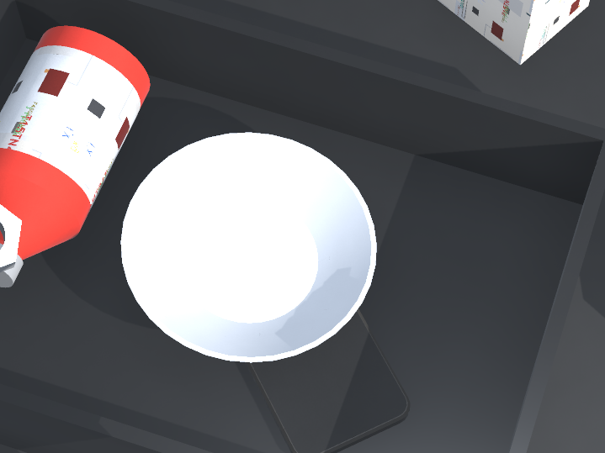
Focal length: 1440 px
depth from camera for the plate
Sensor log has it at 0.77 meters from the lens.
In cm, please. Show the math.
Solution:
Depth = 77.0 cm (given)
There's nothing to calculate: the depth is 77.0 cm.
